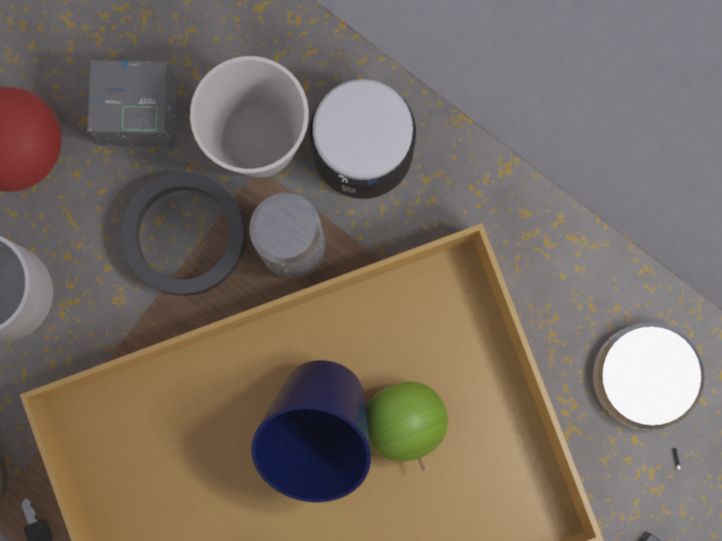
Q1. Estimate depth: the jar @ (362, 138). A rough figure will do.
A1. 1.3 metres

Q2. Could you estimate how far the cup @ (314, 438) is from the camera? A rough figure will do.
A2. 1.3 metres

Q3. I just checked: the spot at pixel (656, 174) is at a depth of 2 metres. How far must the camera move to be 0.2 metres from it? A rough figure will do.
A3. 1.8 metres

